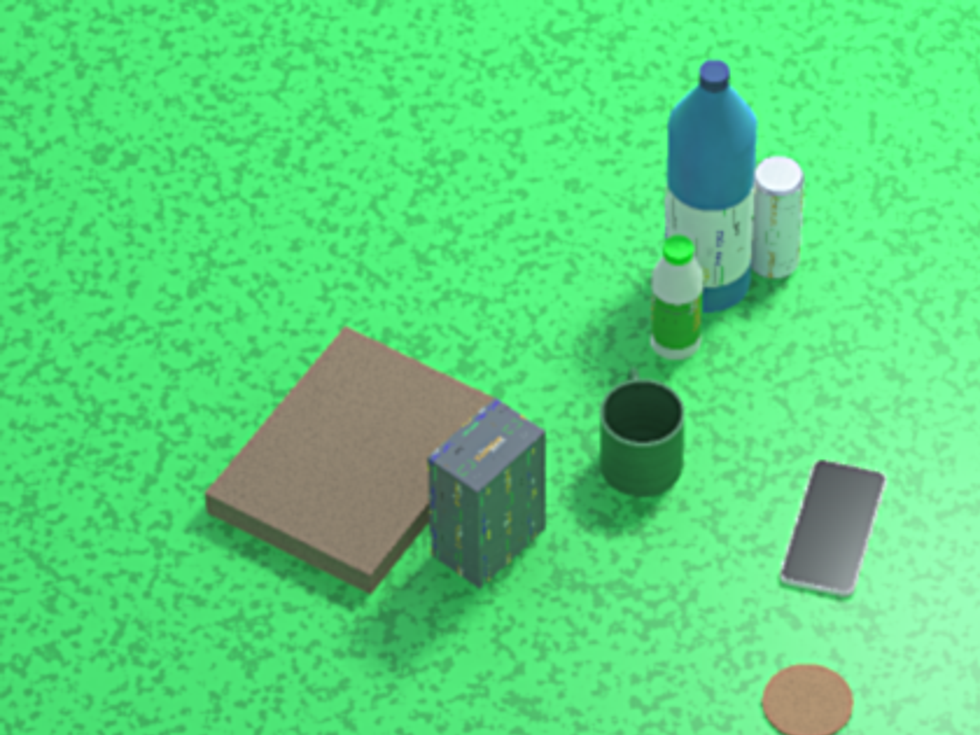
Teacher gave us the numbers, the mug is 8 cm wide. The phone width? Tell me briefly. Width-wise, the phone comes in at 7 cm.
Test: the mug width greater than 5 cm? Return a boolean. true
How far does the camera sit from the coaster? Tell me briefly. In camera coordinates, the coaster has a depth of 435 cm.
